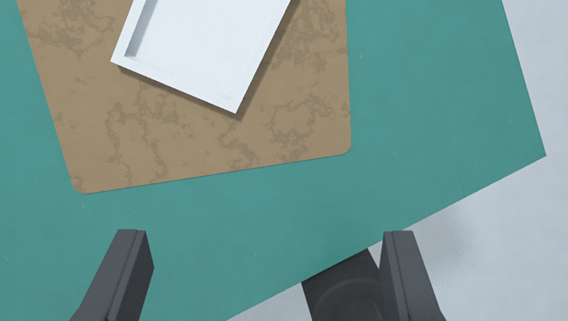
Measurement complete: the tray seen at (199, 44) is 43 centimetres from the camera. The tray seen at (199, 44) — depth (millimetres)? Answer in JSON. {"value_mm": 430}
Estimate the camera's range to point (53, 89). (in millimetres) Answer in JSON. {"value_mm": 430}
